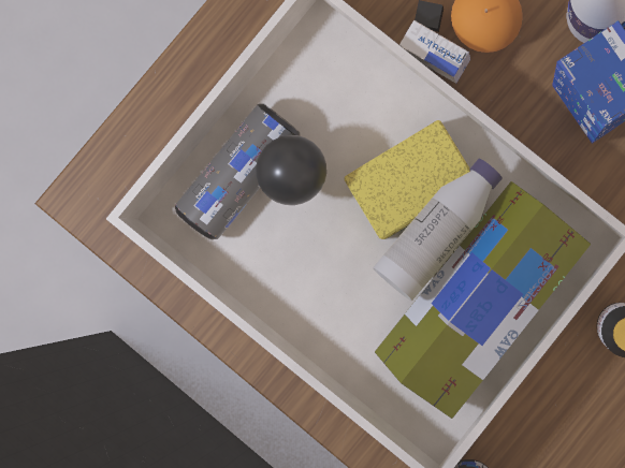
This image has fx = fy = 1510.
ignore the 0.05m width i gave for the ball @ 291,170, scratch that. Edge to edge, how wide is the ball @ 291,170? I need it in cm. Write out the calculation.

Distance ≈ 141.1 cm
Edges: (256, 170), (325, 170)
Size in pixels = 325 − 256 = 69 px
Real size = distance × size in pixels ÷ focal length = 141.1 × 69 ÷ 1510 = 6.4 cm
